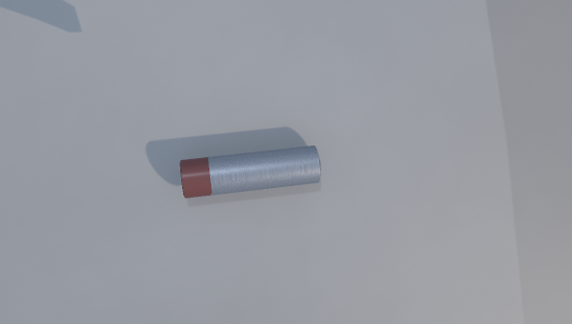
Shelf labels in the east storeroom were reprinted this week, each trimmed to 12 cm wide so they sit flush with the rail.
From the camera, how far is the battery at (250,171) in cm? About 26.3 cm
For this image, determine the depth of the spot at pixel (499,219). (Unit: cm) About 30.6 cm
